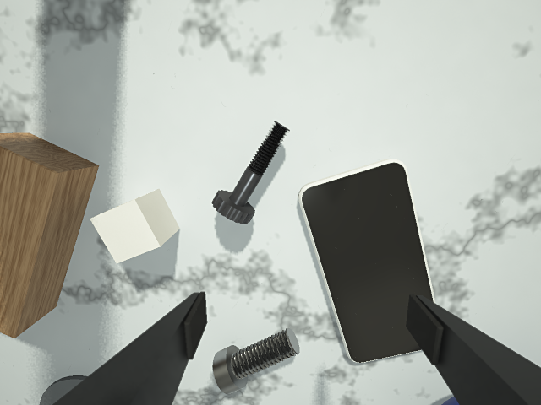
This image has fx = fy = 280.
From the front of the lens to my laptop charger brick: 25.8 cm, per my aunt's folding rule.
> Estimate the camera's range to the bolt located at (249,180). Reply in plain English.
Estimated at 17.4 cm.
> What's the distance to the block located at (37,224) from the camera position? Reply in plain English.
It's roughly 17.1 cm from the lens.
